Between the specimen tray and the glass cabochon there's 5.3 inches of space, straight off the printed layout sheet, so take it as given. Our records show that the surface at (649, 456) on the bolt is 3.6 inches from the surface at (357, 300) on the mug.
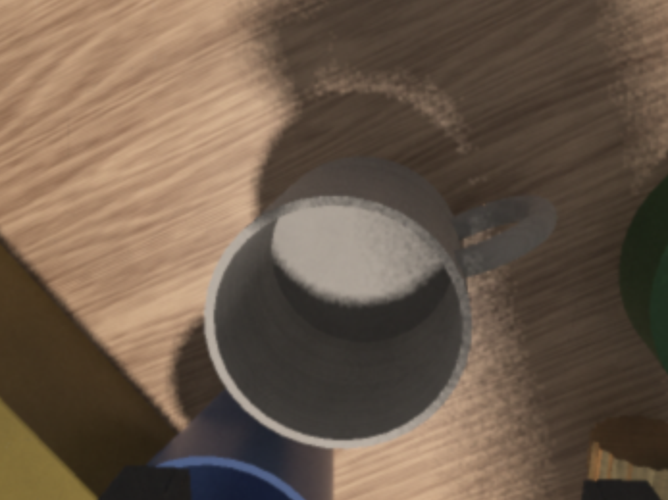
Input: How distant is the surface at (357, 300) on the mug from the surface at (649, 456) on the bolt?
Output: 3.6 inches
